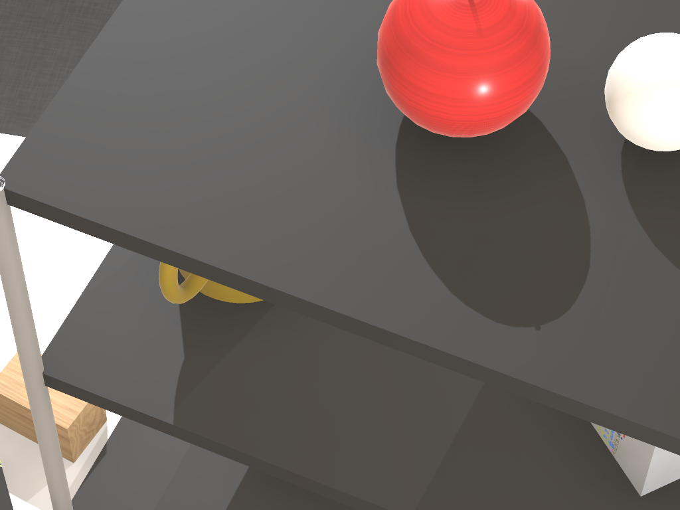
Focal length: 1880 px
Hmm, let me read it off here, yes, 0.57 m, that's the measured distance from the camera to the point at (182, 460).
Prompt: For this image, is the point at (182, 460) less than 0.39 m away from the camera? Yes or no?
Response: no

